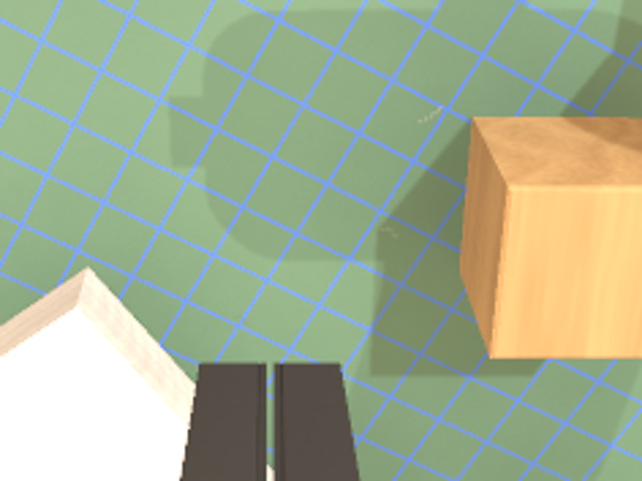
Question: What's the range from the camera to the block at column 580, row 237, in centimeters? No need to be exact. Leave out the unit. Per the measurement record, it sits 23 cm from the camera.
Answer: 23

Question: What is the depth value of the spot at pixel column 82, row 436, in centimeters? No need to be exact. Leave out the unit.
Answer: 27

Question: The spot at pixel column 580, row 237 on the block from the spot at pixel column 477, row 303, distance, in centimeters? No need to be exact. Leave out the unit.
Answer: 3

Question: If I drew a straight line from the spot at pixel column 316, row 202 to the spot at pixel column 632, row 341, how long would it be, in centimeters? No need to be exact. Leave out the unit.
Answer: 8

